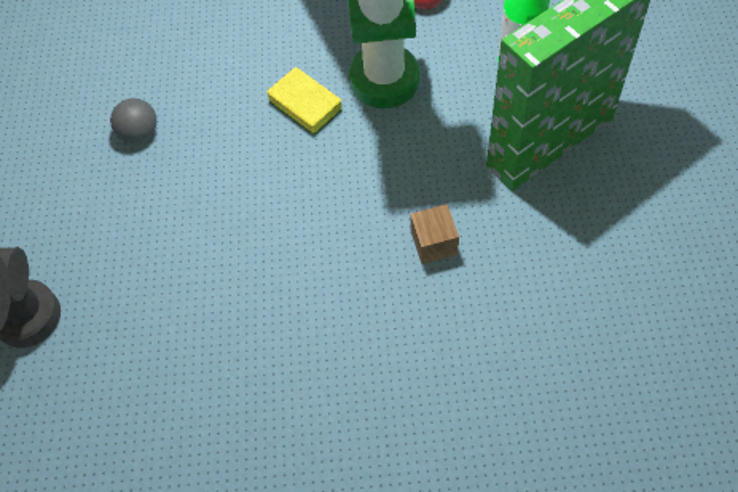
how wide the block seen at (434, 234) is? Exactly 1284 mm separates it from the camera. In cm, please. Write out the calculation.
Depth = 128.4 cm (from the question)
Edge pixels: (413, 239), (454, 228)
Size in the image = √((454 − 413)² + (239 − 228)²) = 42 px
Focal length ≈ 900 px
Actual size = depth × size in the image ÷ focal length = 128.4 × 42 ÷ 900 = 6.0 cm
